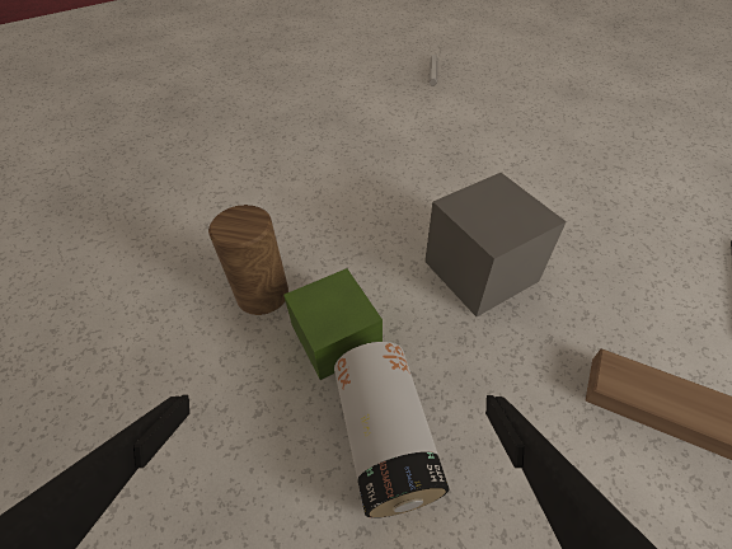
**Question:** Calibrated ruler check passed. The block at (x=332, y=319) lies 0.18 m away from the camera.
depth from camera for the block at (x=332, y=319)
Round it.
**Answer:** 0.18 m

